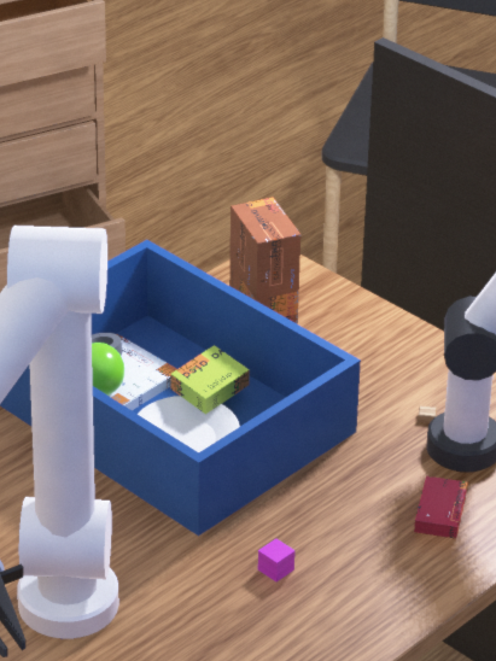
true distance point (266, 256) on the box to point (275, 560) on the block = 0.5 m
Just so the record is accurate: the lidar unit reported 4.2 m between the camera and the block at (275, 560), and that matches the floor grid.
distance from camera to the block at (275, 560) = 4.2 m
